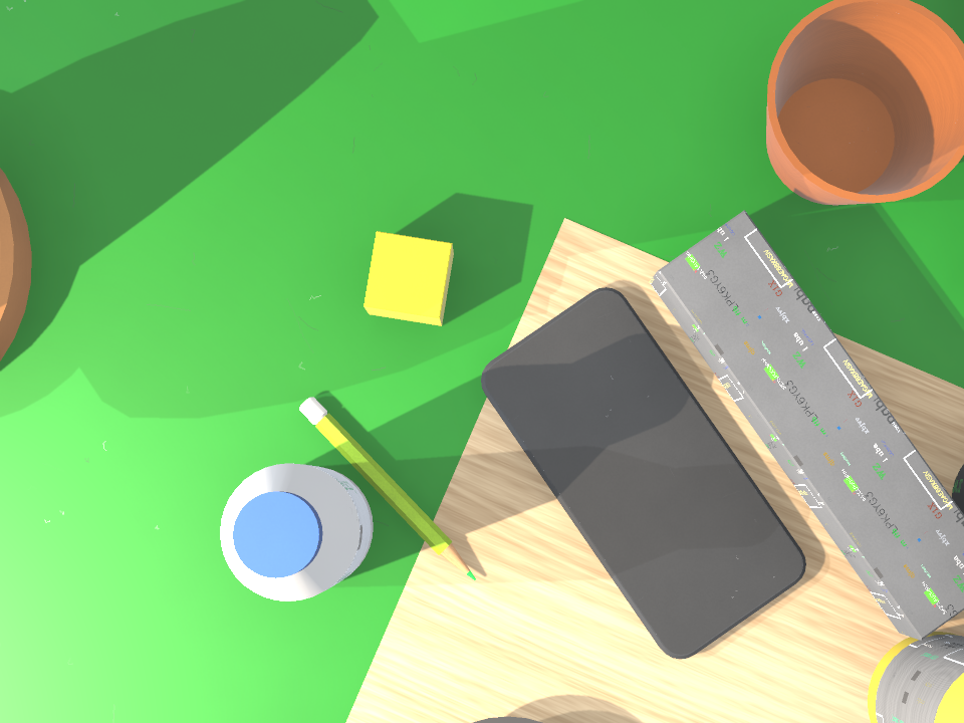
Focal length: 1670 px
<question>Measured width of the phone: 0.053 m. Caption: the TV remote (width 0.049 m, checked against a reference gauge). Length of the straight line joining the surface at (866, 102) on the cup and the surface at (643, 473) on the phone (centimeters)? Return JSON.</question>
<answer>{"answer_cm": 13.7}</answer>
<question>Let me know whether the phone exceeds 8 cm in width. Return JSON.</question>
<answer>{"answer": false}</answer>
